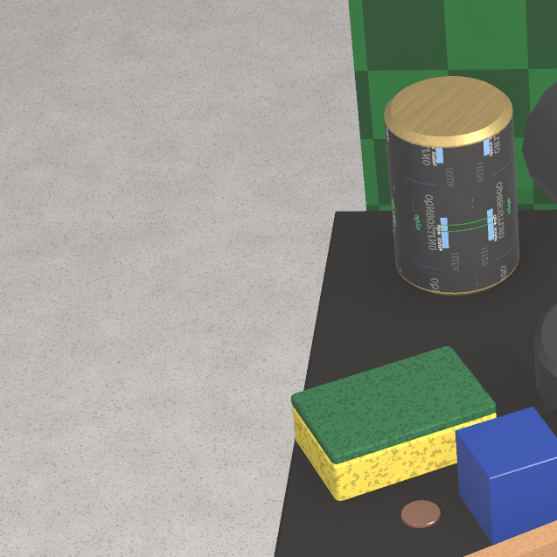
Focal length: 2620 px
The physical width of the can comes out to 0.07 m.
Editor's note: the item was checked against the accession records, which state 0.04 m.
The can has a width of 0.04 m.
